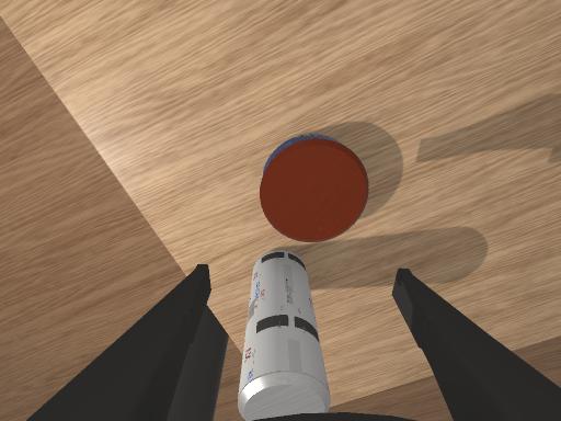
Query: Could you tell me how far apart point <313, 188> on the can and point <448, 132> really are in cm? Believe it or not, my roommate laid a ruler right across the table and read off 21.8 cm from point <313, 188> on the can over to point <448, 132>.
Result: 21.8 cm
